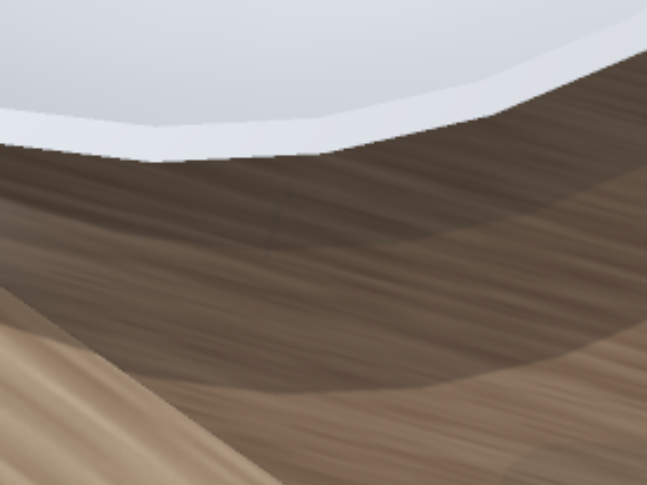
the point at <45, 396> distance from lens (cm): 13
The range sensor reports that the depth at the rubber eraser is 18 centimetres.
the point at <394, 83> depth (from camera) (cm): 11
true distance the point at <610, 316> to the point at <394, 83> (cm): 4
